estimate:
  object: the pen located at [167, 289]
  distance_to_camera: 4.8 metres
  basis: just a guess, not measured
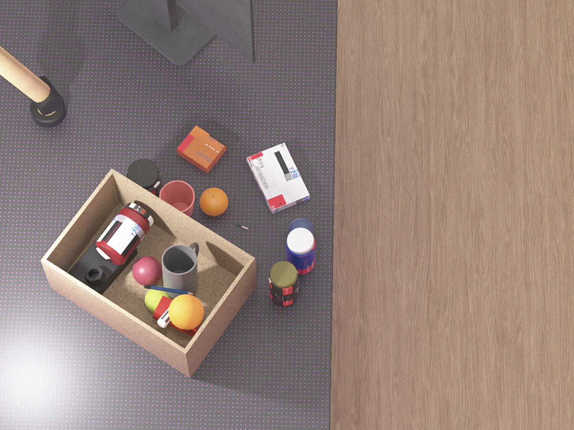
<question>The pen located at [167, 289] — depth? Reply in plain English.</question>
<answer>The camera is separated from the pen located at [167, 289] by 3.98 metres.</answer>
